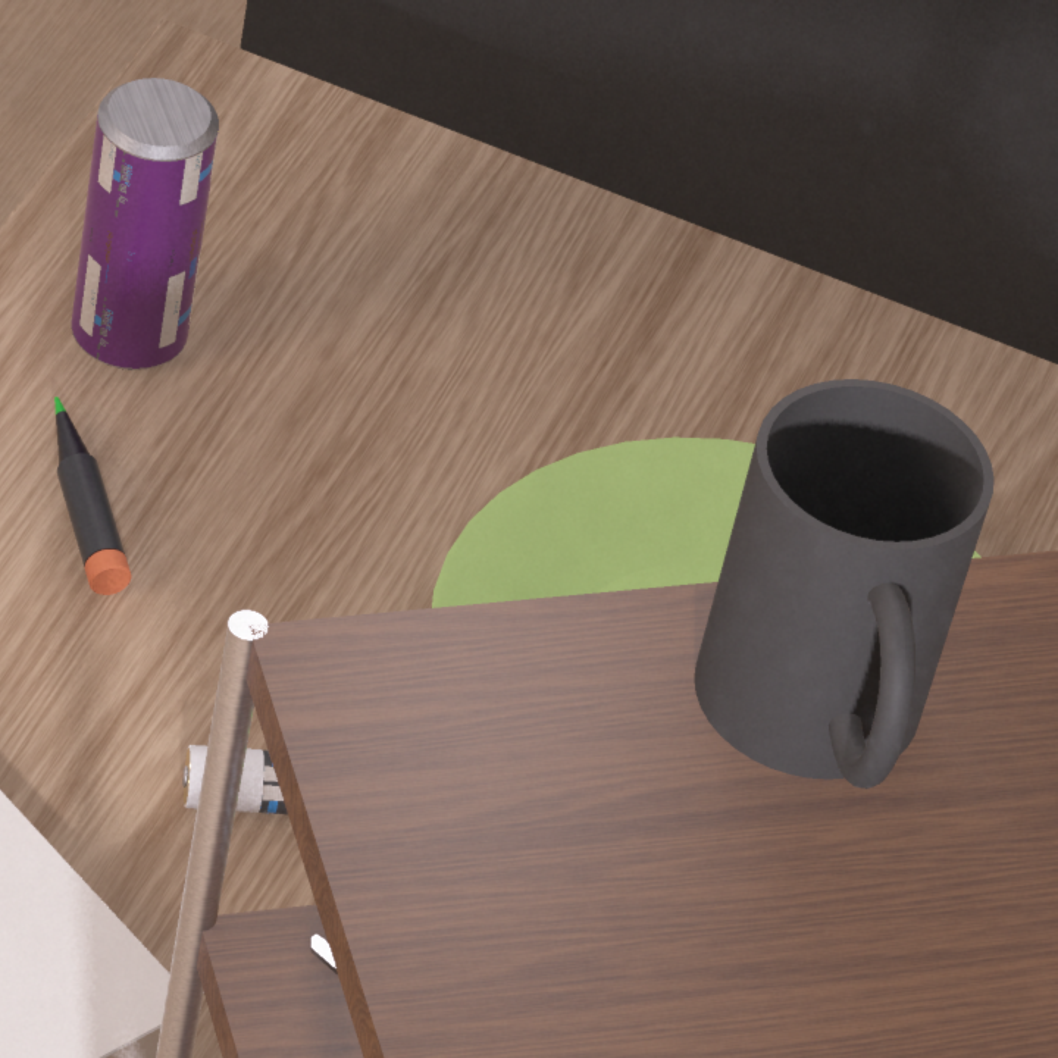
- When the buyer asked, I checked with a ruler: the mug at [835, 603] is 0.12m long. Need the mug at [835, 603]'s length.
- 0.12m
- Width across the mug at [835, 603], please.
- 0.07m
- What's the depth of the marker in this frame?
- 2.1m
